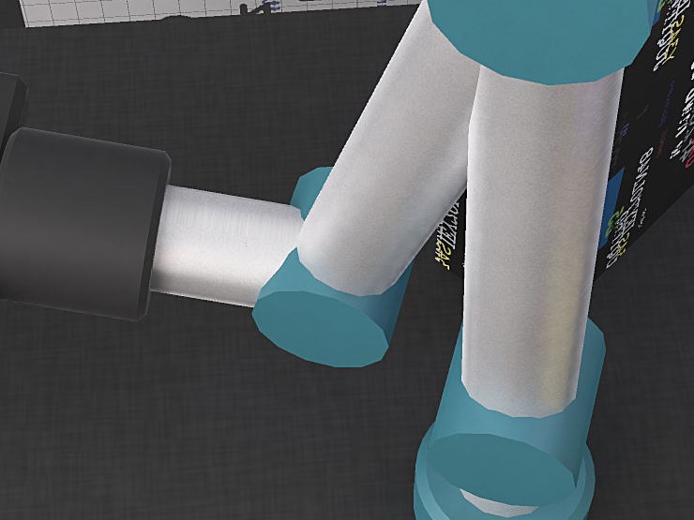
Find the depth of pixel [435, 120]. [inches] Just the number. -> 19
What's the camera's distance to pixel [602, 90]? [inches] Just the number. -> 17.4
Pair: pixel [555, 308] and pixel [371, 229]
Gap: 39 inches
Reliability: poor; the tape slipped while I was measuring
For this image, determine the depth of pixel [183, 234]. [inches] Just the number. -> 25
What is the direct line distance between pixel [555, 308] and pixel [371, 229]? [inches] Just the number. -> 2.8
